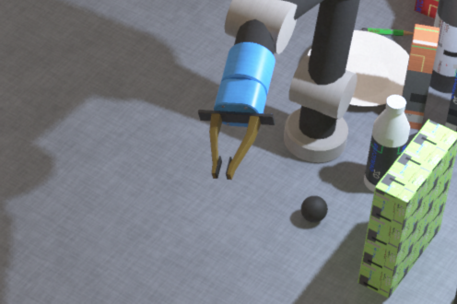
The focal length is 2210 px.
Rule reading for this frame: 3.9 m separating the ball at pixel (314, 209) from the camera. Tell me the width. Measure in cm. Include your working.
Distance ≈ 390.0 cm, as given
Edge pixels: (304, 199), (323, 218)
Span in pixels = √((323 - 304)² + (218 - 199)²) = 27 px
Real span = distance · span in pixels / focal length = 390.0 · 27 / 2210 = 4.8 cm
